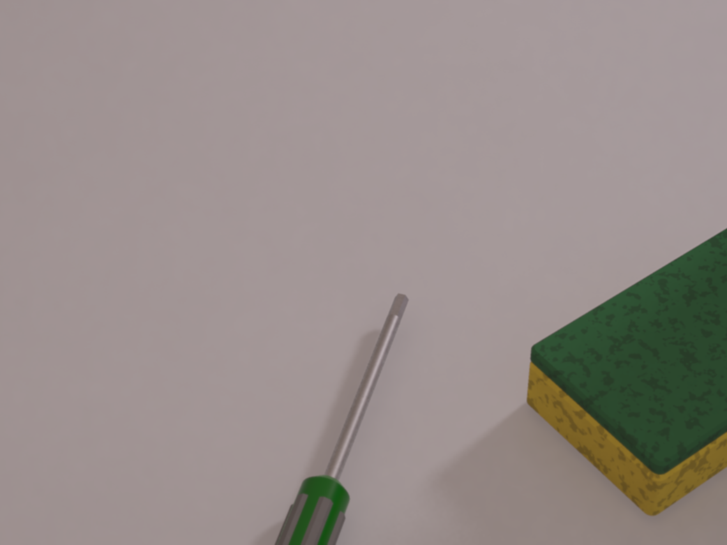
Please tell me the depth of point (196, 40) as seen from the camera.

Around 636 millimetres.

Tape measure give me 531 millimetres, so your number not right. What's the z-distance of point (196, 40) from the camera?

531 millimetres.

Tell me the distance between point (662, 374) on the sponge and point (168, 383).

Around 129 millimetres.

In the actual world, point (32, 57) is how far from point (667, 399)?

Around 247 millimetres.

